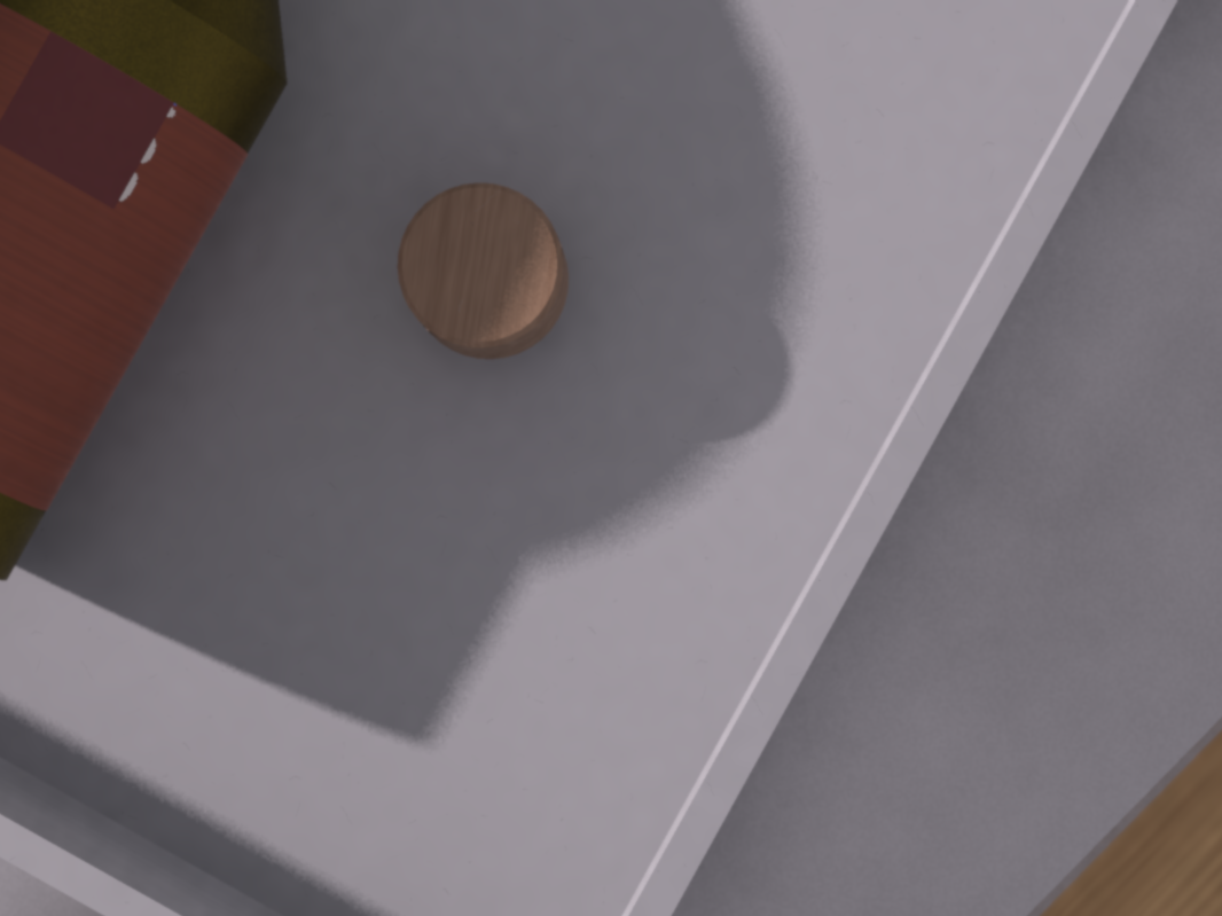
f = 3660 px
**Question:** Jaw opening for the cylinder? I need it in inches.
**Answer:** 1.3 inches.

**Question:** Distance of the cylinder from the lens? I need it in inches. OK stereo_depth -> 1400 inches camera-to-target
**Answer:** I think there's been a mix-up: it looks like 27 inches, not 1400 inches.

